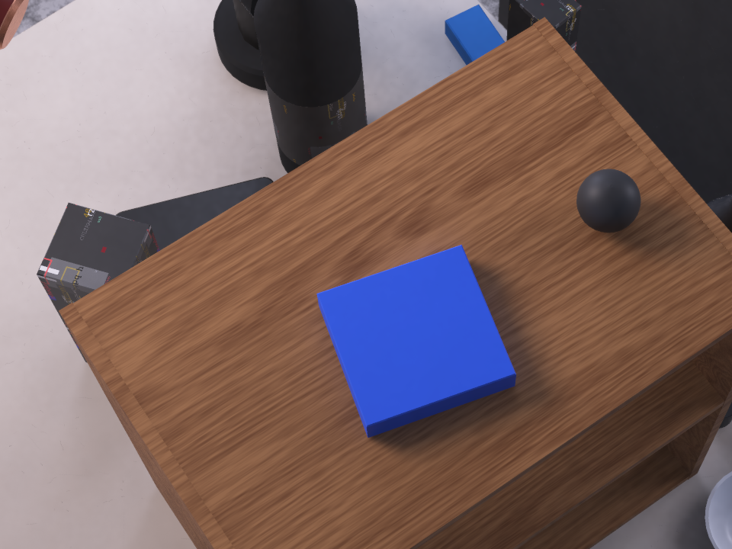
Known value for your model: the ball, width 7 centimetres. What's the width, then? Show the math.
Real size ≈ 7.0 cm (as stated)
Answer: 7.0 cm
